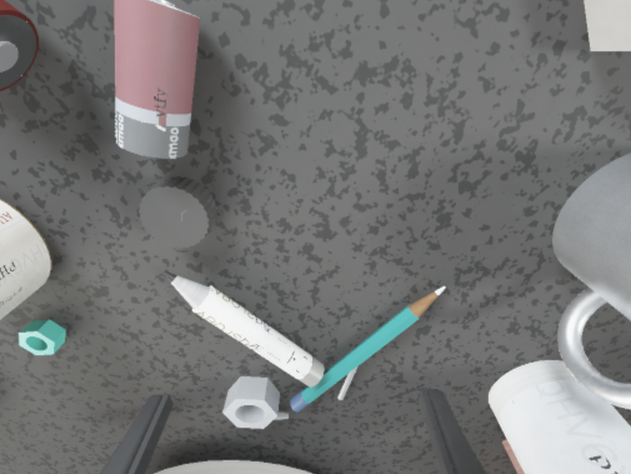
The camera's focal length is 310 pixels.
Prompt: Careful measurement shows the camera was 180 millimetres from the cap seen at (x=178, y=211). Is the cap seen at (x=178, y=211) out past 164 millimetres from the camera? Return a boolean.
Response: true

